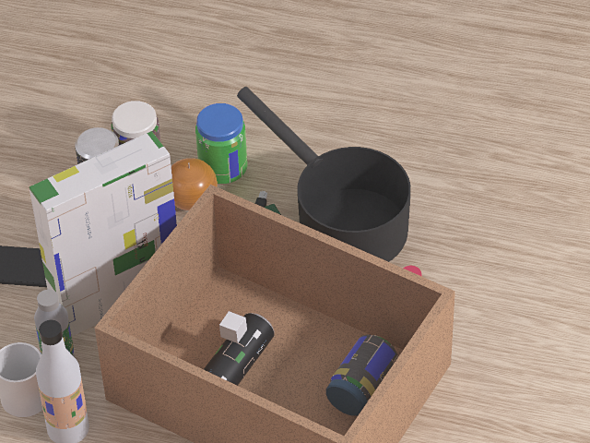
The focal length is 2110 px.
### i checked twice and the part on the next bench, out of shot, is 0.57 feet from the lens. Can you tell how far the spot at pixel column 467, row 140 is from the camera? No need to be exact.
11 feet

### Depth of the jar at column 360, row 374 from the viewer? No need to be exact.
10 feet

